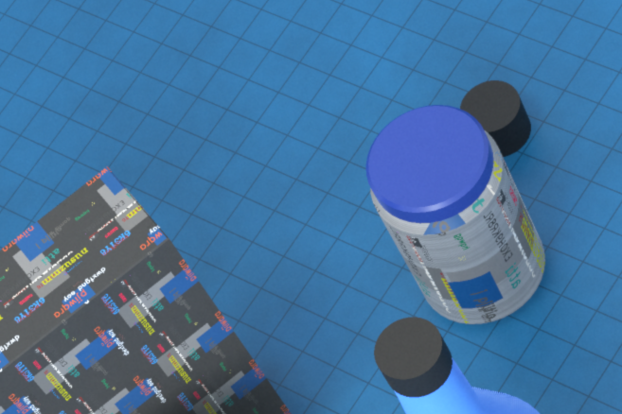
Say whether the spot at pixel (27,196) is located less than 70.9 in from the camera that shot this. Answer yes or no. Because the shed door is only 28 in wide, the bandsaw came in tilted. Yes
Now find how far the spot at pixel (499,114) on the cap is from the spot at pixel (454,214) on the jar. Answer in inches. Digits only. 5.8
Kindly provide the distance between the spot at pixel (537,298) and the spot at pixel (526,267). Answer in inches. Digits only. 1.2
